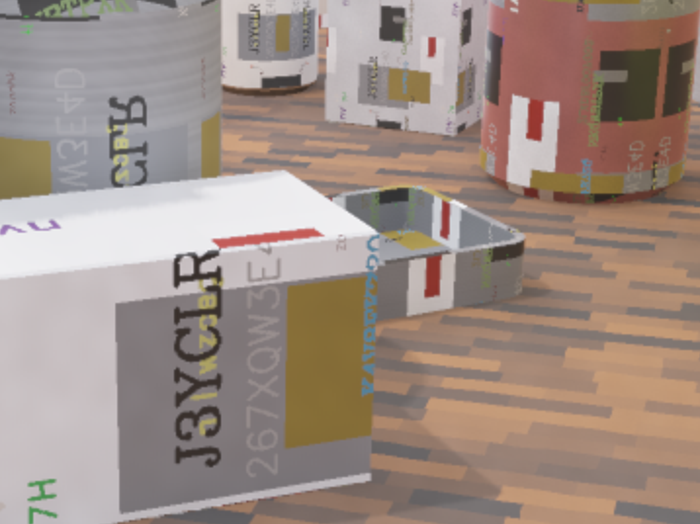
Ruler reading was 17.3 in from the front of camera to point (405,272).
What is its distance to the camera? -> 17.3 in
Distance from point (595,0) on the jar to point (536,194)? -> about 2.4 in
